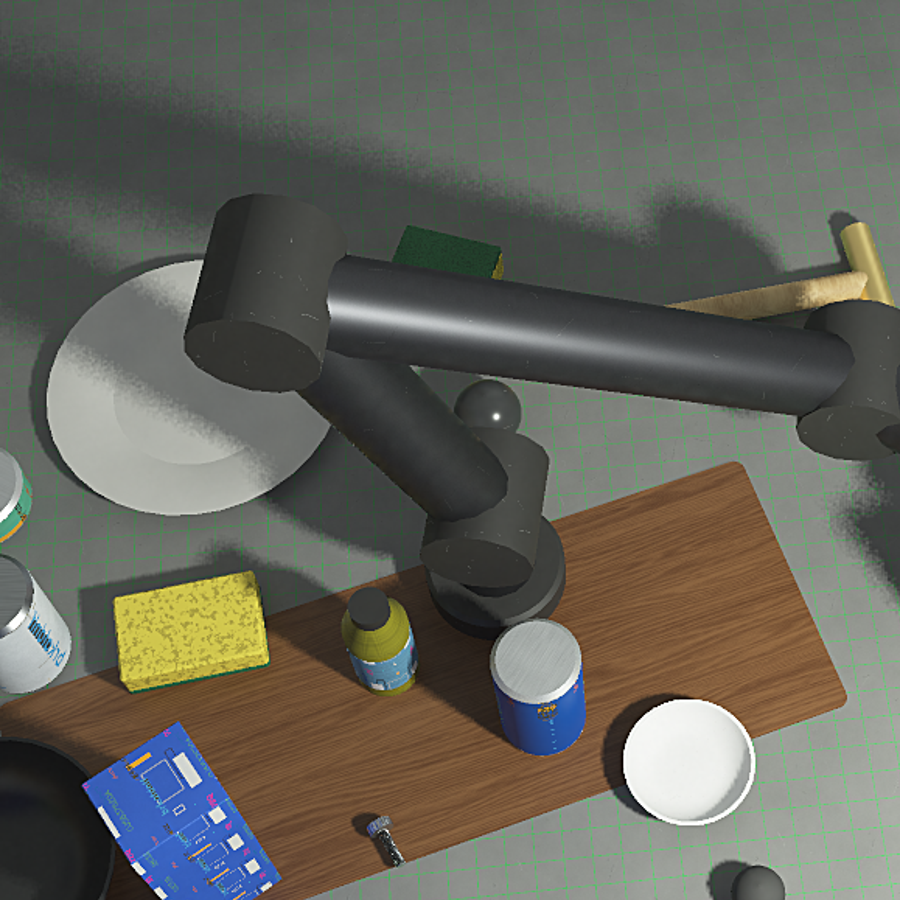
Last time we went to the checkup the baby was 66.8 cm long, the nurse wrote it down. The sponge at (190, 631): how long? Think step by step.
Distance from the camera ≈ 143.1 cm
Endpoints: (117, 647), (263, 617)
Size in the image = √((263 − 117)² + (647 − 617)²) = 149 px
Focal length ≈ 1830 px
True size = distance from the camera × size in the image ÷ focal length = 143.1 × 149 ÷ 1830 = 11.7 cm
